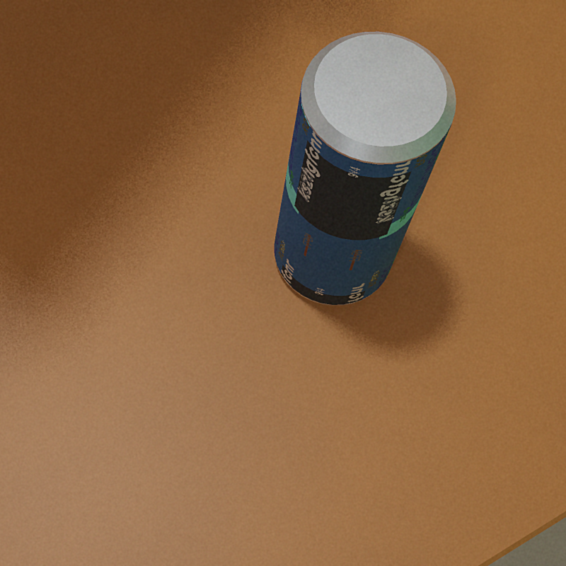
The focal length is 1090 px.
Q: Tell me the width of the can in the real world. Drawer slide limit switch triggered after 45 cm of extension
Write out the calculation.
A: Distance from the camera ≈ 39.6 cm
Edges: (291, 140), (421, 195)
Span in the image = √((421 - 291)² + (195 - 140)²) = 141 px
Real span = distance from the camera × span in the image / focal length = 39.6 × 141 / 1090 = 5.1 cm
